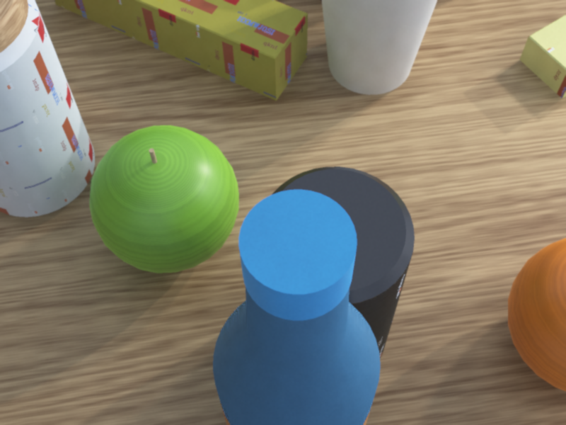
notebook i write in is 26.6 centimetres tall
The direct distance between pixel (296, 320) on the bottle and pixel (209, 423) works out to 21.9 centimetres.
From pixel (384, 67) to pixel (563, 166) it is 12.7 centimetres.
